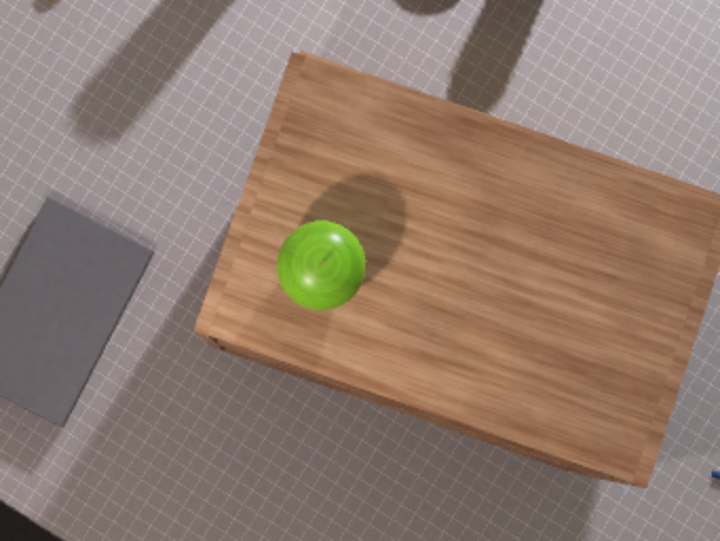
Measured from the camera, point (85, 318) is 212 cm away.
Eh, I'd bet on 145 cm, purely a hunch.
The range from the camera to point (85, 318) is 212 cm.
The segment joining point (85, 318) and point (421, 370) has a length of 51 cm.
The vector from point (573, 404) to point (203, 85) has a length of 62 cm.
